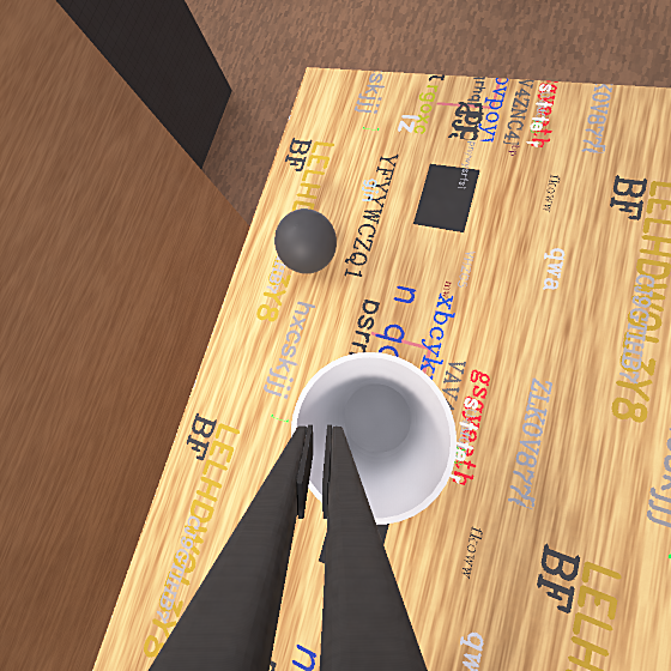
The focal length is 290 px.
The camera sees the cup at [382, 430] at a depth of 25 centimeters.
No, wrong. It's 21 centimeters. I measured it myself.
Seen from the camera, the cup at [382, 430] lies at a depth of 21 centimeters.
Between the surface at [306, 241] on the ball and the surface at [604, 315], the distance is 21 centimeters.
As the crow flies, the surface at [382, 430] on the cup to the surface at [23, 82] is 49 centimeters.
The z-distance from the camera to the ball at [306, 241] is 20 centimeters.
